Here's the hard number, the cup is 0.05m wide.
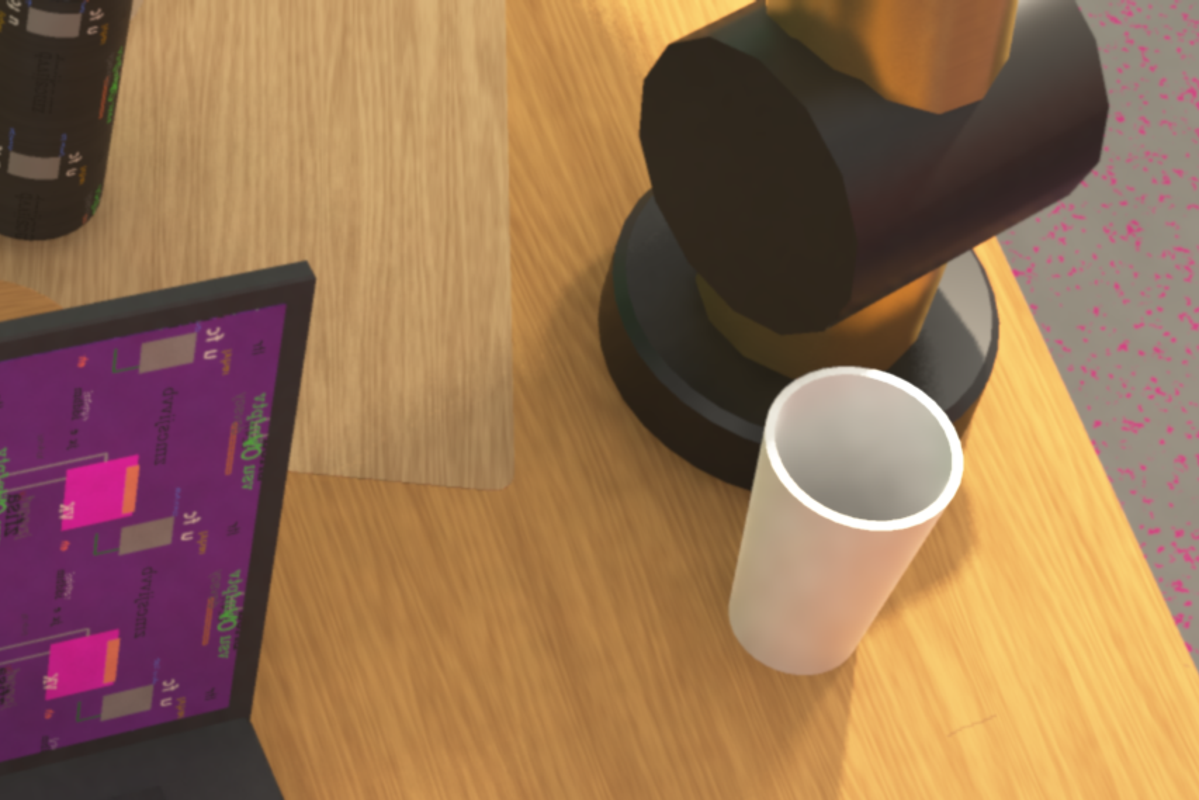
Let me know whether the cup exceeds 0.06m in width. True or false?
false
